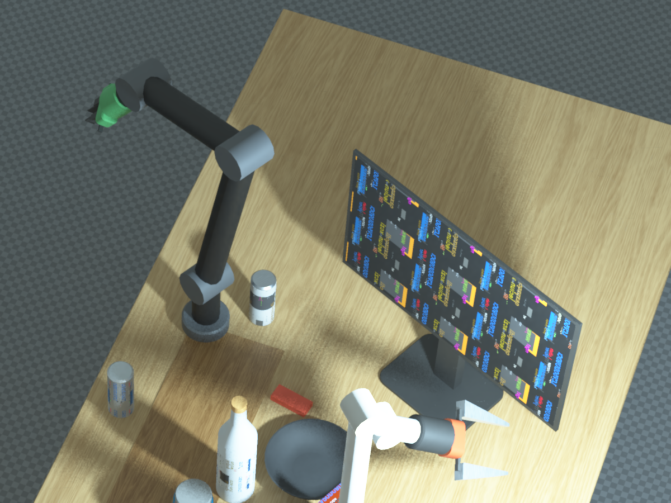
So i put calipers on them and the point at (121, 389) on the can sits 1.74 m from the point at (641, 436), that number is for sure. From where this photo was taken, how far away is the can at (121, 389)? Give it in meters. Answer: 5.1 m
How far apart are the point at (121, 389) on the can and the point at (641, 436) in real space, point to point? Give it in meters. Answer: 1.74 m
